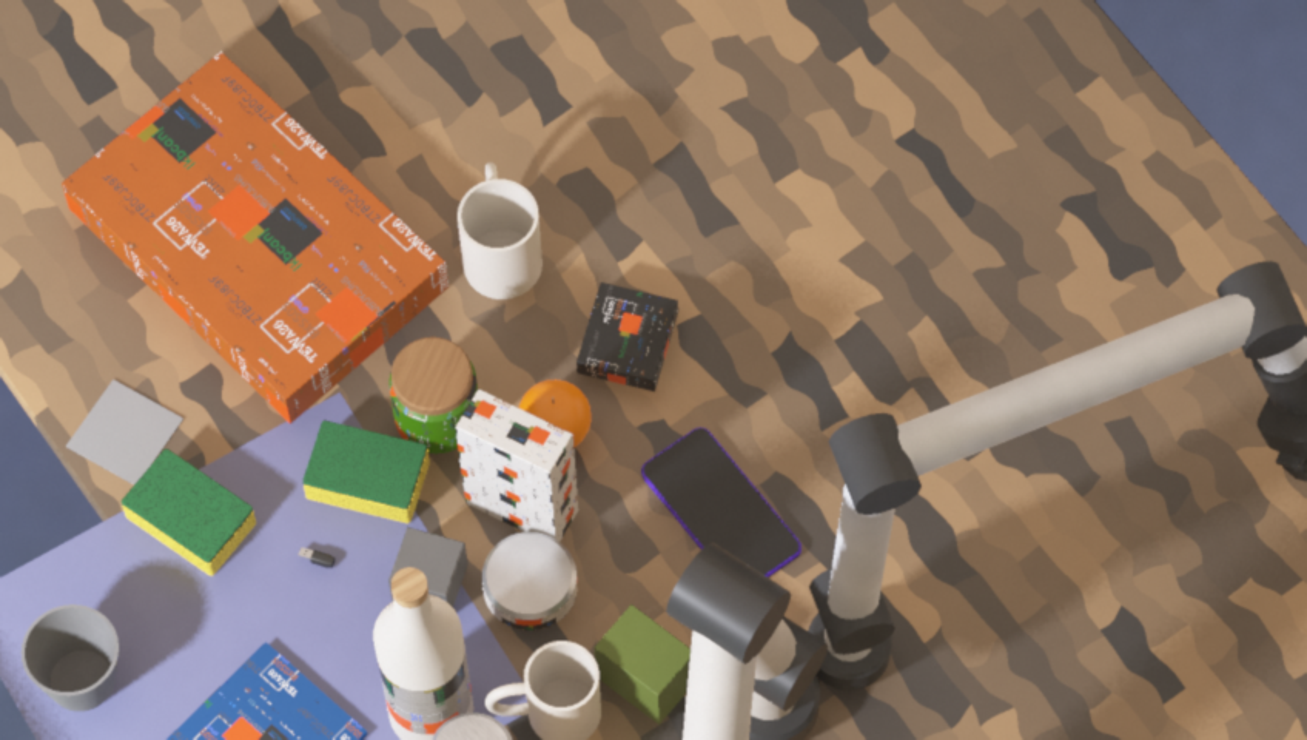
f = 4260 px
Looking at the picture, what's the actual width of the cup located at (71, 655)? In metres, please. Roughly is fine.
roughly 0.1 m
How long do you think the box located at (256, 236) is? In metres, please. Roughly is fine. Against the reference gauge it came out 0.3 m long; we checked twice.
It's 0.3 m long.
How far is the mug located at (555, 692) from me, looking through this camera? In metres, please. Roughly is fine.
3.6 m from the camera.
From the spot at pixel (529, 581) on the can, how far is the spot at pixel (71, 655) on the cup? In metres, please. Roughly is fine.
I get 0.4 m.
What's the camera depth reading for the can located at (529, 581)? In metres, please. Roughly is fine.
The depth is 3.6 m.
